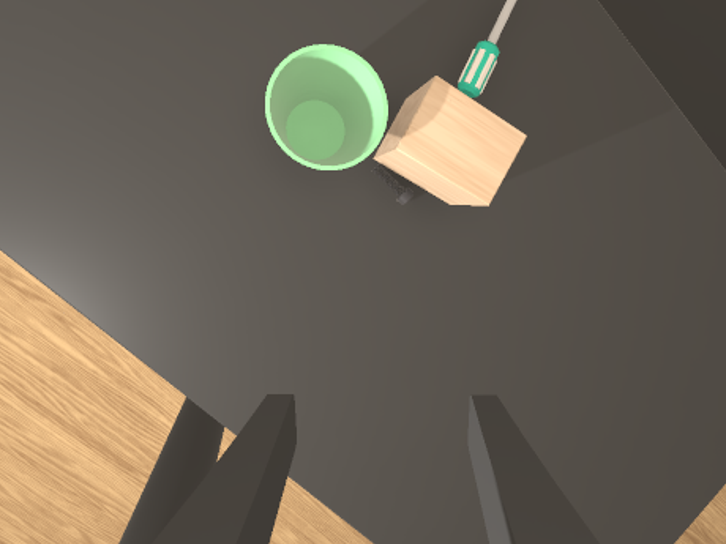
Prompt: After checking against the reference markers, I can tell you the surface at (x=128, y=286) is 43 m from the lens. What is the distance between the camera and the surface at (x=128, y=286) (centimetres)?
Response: It looks closer to 43.1 centimetres, so I'd double-check that 43 m.

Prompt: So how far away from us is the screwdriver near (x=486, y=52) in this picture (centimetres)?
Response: Approx. 43.1 centimetres.

